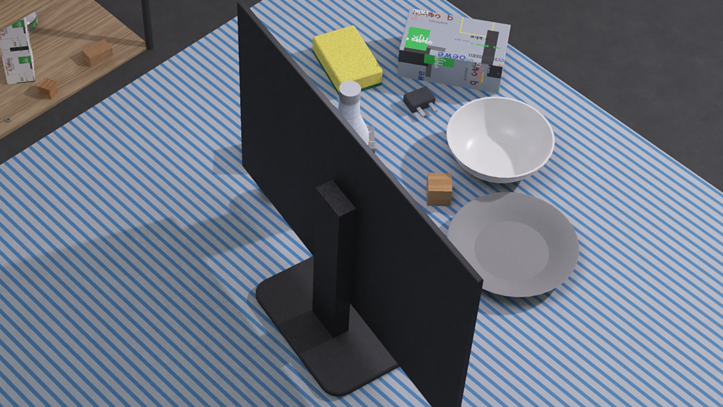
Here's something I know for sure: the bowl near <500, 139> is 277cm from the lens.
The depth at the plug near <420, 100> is 280cm.
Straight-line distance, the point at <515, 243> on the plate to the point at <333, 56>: 53cm.
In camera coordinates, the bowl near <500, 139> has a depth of 277cm.
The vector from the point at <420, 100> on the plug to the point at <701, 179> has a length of 54cm.
